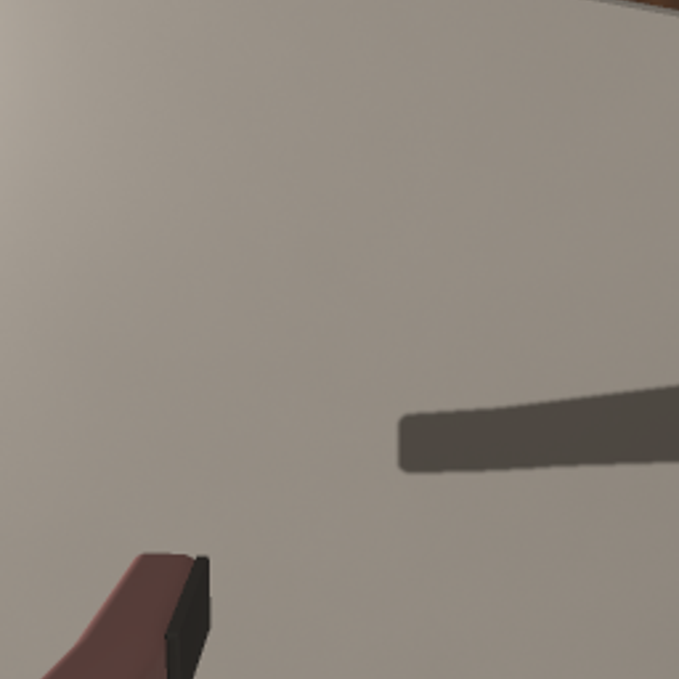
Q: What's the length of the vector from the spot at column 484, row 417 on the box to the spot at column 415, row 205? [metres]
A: 0.036
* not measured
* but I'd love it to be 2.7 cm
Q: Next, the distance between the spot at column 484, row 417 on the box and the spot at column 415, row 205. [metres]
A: 0.036
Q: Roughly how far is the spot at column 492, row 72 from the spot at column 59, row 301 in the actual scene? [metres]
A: 0.073
